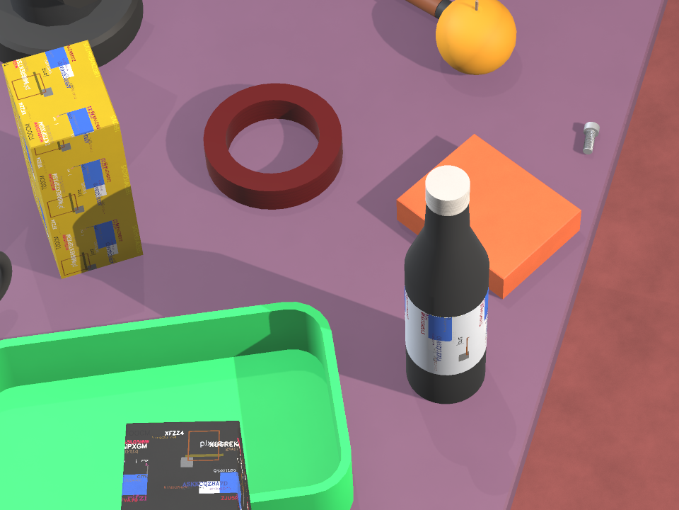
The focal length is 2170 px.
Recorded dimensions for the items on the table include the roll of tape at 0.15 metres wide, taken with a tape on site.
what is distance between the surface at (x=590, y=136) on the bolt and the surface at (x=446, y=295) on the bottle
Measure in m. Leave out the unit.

0.41

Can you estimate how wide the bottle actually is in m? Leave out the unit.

0.08

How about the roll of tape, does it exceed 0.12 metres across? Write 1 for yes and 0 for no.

1

